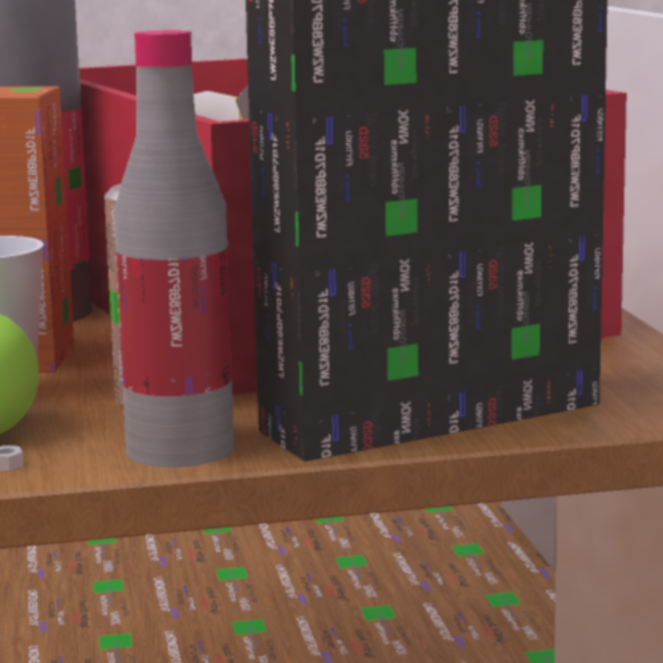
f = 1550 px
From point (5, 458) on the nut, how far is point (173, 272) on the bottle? 137 millimeters
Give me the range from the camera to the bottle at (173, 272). 813 millimeters
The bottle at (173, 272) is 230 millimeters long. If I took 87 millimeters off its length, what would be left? 143 millimeters
